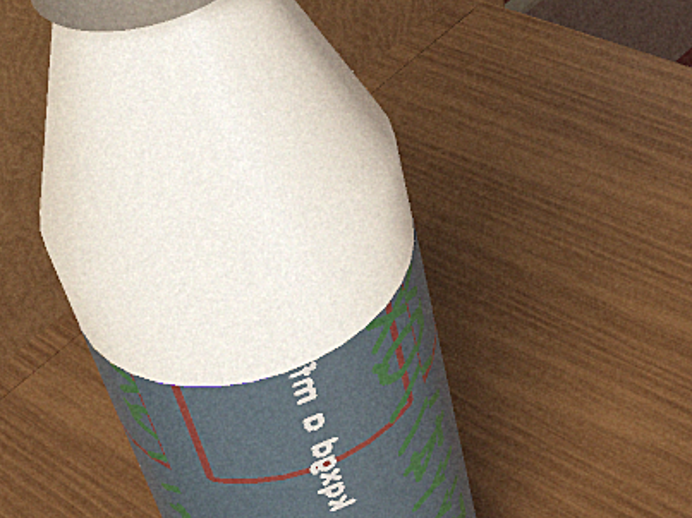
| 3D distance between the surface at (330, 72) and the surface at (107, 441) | 6 inches |
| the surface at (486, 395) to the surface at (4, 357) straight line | 21.6 inches |
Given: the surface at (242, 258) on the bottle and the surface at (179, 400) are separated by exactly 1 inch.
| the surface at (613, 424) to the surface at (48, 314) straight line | 21.4 inches |
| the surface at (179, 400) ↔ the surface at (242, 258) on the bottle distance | 1 inch |
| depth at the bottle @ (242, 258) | 6.9 inches |
